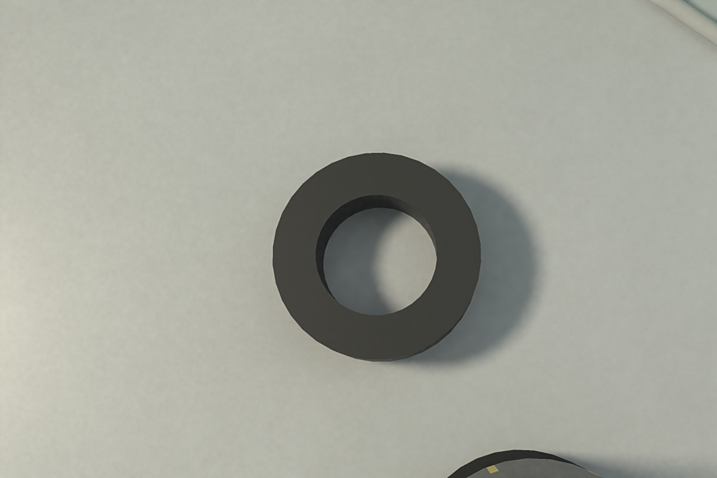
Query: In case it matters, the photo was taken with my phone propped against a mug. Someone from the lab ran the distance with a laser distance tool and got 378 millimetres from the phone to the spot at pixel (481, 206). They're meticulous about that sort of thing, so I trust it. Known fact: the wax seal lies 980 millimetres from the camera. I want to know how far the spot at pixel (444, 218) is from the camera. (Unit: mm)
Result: 353
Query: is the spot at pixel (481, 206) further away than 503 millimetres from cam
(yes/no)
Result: no
